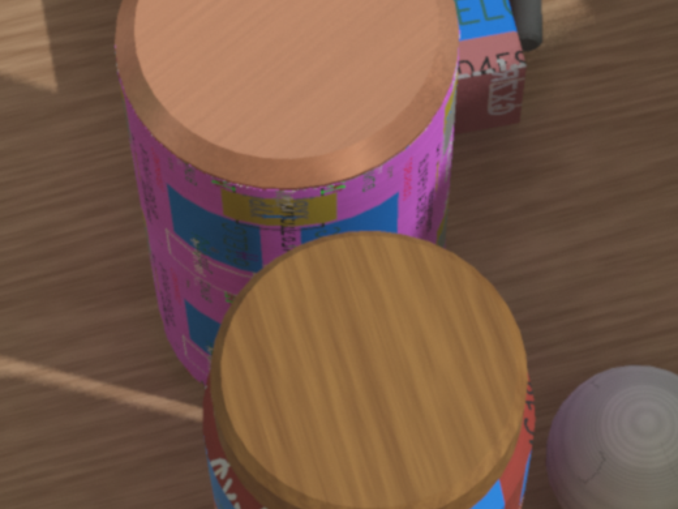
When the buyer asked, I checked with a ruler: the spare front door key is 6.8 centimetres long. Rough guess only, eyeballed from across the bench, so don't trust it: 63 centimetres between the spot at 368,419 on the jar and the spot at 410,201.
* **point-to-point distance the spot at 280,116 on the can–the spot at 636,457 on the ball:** 11.7 centimetres.
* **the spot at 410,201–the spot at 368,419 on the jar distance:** 6.9 centimetres.
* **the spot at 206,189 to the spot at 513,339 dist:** 6.9 centimetres.
